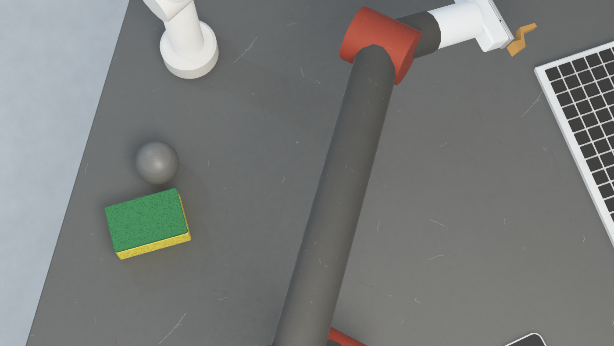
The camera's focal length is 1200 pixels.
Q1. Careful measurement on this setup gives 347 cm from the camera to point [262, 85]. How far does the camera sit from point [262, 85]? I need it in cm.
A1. 347 centimetres

